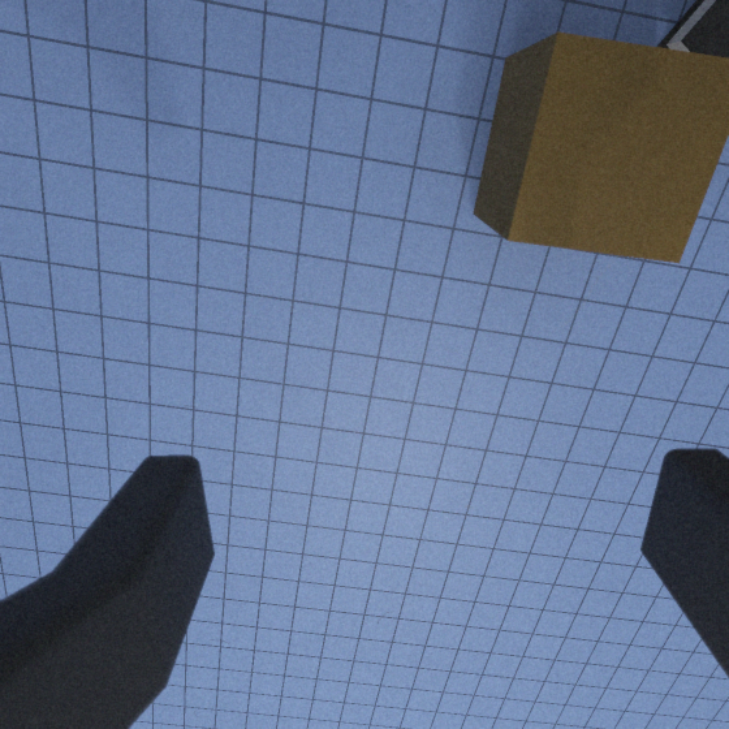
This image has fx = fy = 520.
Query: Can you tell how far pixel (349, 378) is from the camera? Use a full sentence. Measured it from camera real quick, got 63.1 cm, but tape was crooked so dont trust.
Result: Relative to the camera, pixel (349, 378) sits at a depth of 18.4 cm.
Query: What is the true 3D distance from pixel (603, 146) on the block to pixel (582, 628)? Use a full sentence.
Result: Going straight from pixel (603, 146) on the block to pixel (582, 628) covers 21.6 cm.
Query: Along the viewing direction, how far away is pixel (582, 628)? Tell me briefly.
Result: The camera is separated from pixel (582, 628) by 23.8 cm.
